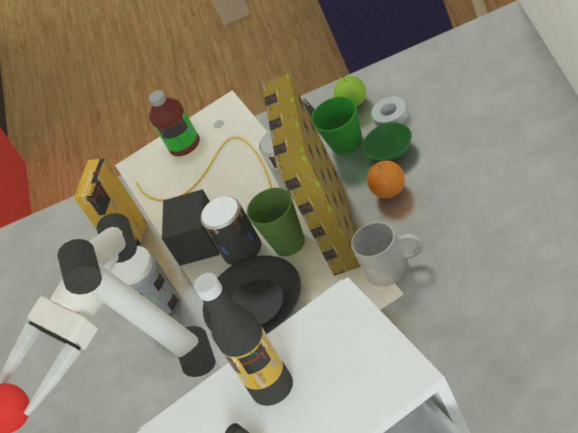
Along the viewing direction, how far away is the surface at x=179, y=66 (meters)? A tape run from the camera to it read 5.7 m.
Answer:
The camera is separated from the surface at x=179, y=66 by 5.7 m.
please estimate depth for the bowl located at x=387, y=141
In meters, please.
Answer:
In camera coordinates, the bowl located at x=387, y=141 has a depth of 3.29 m.
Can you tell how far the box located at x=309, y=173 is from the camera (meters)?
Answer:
Measured from the camera, the box located at x=309, y=173 is 2.83 m away.
